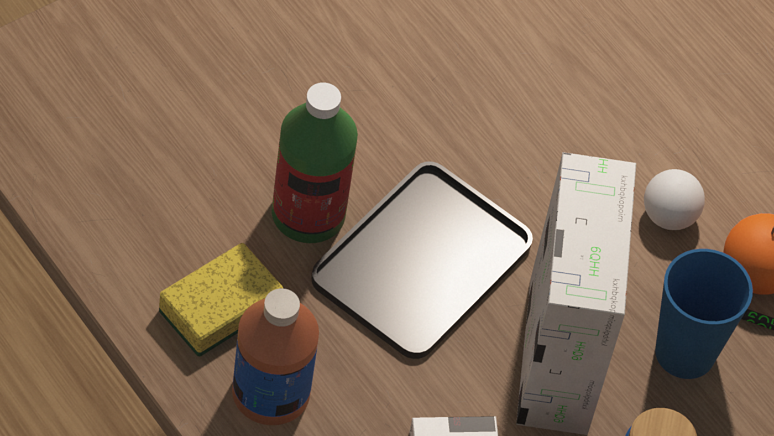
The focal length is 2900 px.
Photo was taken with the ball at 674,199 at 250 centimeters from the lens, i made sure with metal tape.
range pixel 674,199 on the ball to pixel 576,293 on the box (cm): 27
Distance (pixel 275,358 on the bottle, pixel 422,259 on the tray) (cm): 23
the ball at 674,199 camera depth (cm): 250
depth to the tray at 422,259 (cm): 249
